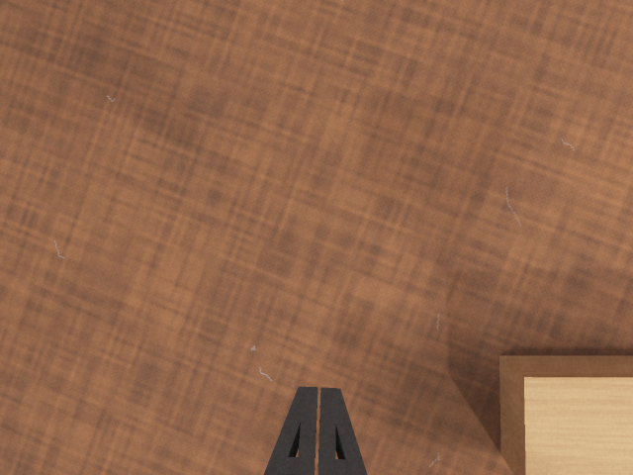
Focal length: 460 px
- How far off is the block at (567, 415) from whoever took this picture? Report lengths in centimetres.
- It's roughly 13.8 cm from the lens.
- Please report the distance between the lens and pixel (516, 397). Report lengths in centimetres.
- I'd estimate 14.5 cm.
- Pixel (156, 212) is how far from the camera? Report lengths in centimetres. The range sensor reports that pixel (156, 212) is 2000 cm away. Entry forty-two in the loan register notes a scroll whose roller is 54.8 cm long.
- About 17.2 cm, going by the photo. Is 2000 cm a typo?
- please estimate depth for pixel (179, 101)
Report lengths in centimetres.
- About 17 cm.
